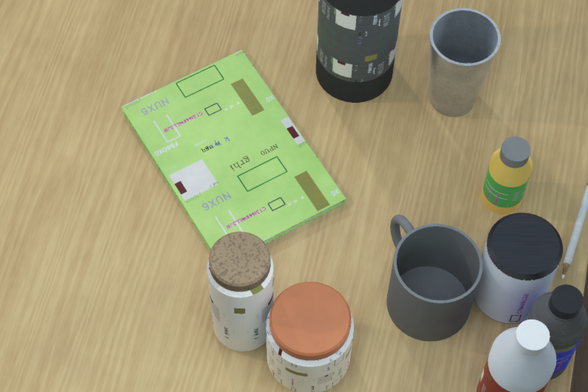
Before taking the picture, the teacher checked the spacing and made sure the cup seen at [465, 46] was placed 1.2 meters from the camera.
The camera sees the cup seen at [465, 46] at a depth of 1.2 meters.
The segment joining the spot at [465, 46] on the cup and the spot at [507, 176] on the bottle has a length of 0.15 meters.
